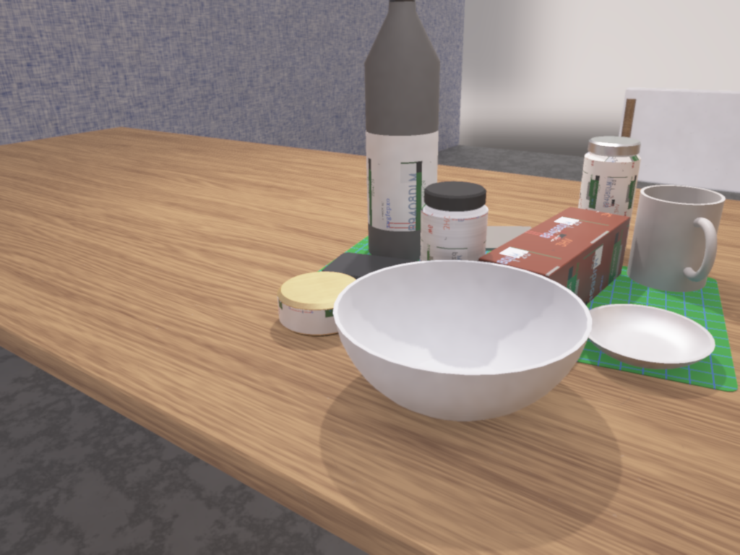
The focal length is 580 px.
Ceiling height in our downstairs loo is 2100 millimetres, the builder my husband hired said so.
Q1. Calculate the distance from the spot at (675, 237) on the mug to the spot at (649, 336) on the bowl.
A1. It's about 138 millimetres.

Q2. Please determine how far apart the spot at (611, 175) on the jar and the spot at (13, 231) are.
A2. Just about 844 millimetres.

